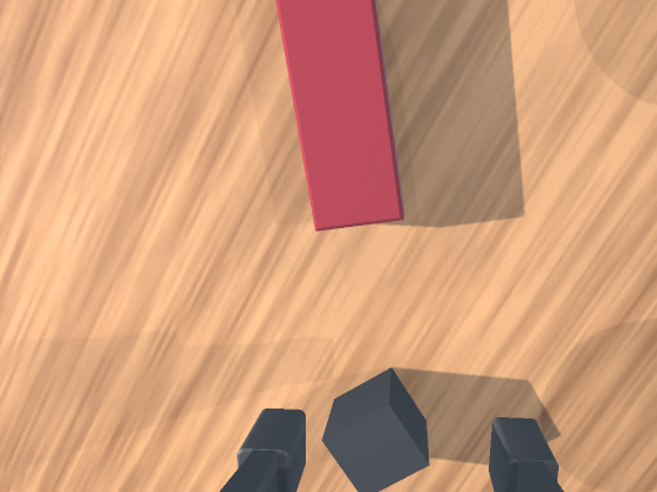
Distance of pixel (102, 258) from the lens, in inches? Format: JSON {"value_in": 7.8}
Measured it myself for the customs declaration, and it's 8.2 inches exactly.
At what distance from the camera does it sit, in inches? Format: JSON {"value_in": 8.2}
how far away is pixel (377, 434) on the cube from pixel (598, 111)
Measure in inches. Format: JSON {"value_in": 5.9}
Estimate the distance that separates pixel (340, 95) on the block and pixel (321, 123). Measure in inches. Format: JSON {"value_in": 0.4}
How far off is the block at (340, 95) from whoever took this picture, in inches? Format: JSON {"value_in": 6}
